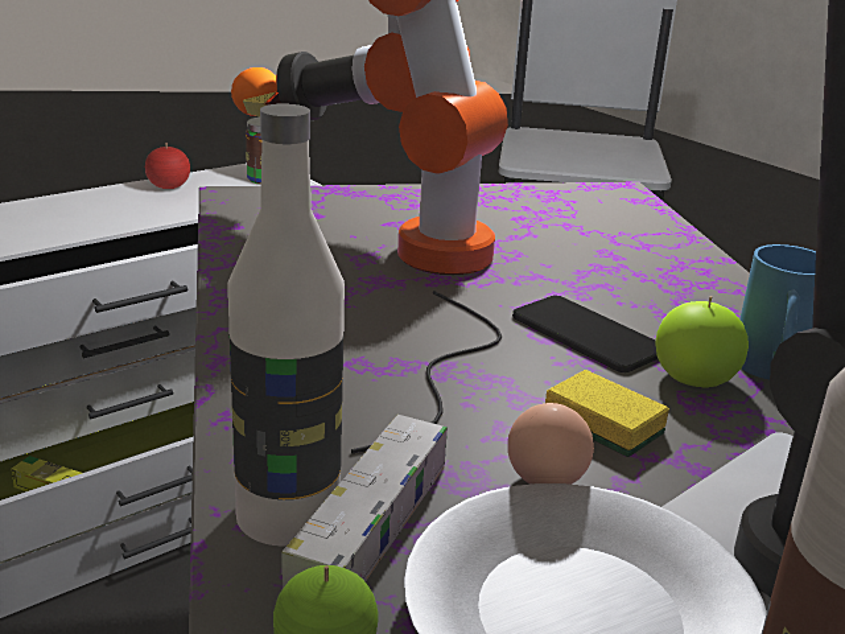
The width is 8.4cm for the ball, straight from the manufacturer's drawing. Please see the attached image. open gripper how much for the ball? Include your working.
Actual size = 8.4 cm (your figure)
So the width is 8.4 cm.
